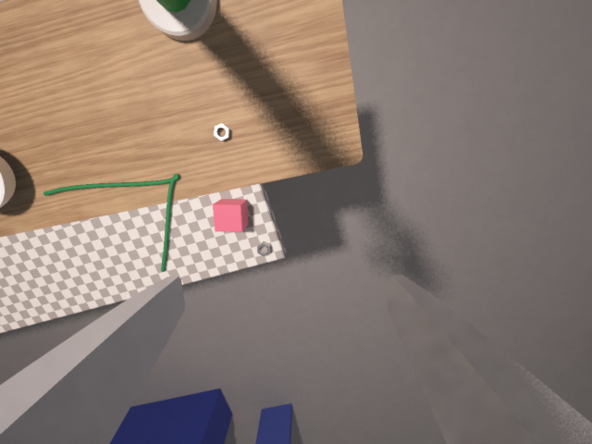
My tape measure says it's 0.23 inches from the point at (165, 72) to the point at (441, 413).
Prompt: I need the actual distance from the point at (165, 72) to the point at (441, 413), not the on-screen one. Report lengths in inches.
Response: I think there's been a mix-up: it looks like 16.9 inches, not 0.23 inches.

